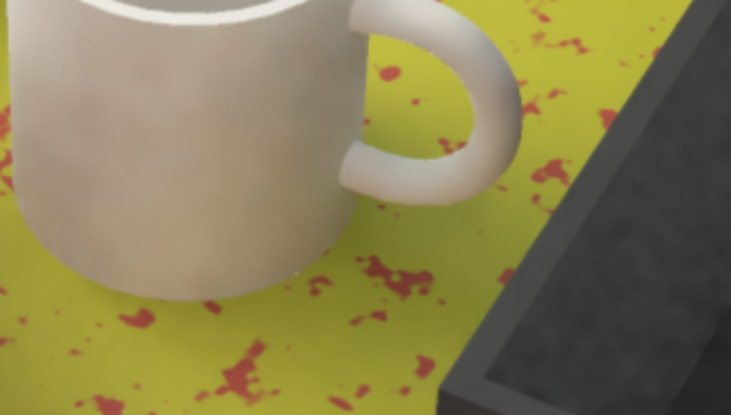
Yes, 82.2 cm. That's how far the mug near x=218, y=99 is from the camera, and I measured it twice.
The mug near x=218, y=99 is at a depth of 82.2 cm.
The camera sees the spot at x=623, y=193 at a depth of 72.4 cm.
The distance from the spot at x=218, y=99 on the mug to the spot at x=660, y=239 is 11.3 cm.
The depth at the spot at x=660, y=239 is 77.2 cm.
